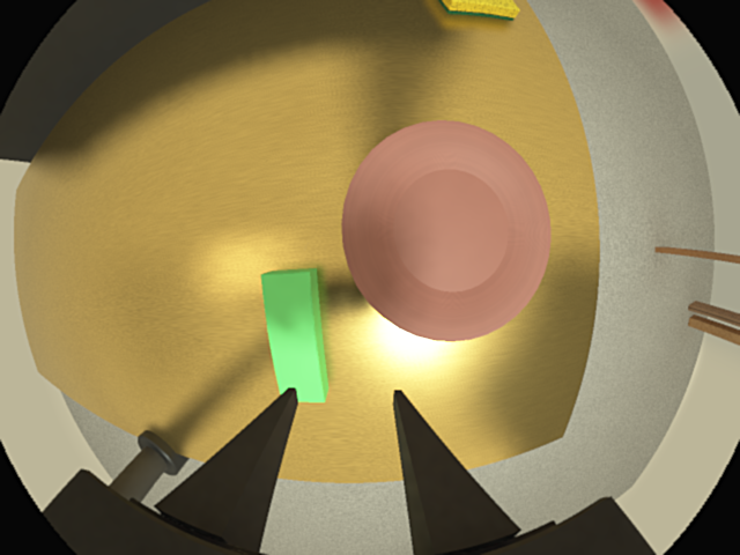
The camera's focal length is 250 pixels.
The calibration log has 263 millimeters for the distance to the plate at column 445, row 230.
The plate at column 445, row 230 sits 263 millimeters from the camera.
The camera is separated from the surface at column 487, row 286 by 269 millimeters.
